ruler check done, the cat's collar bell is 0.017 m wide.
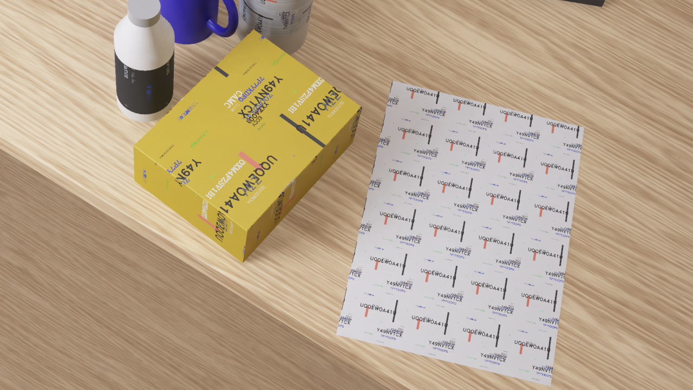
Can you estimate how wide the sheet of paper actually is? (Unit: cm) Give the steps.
Distance ≈ 128.8 cm
Opposite edges: (363, 209), (567, 254)
Apparent size = √((567 − 363)² + (254 − 209)²) = 209 px
Focal length ≈ 1290 px
Real size = distance × apparent size ÷ focal length = 128.8 × 209 ÷ 1290 = 20.9 cm
